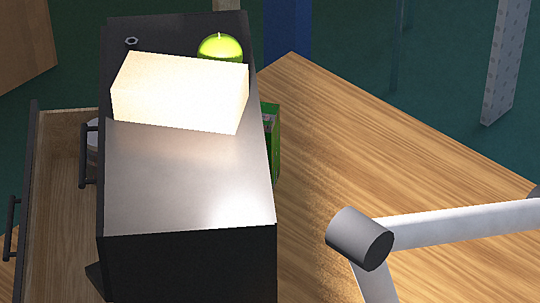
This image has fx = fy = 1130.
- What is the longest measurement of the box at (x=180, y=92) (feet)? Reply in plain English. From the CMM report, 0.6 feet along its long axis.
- The true length of the box at (x=180, y=92), not its pixel size, is 0.6 feet.
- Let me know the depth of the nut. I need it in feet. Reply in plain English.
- The nut sits 5.5 feet from the camera.
